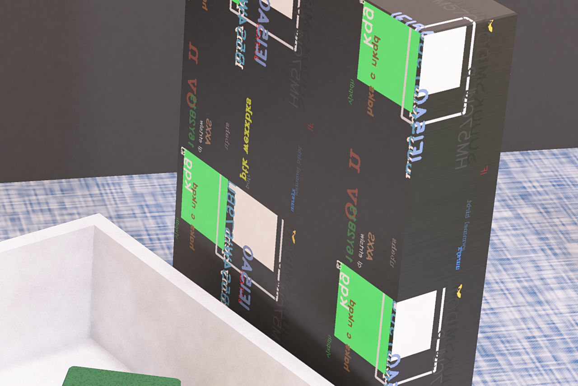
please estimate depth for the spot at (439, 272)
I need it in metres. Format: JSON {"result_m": 1.04}
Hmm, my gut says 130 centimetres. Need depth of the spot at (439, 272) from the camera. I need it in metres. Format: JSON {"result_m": 1.04}
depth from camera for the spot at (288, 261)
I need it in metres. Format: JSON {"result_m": 1.101}
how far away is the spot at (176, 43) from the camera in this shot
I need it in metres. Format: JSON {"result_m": 1.387}
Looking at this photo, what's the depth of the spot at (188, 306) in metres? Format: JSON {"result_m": 1.145}
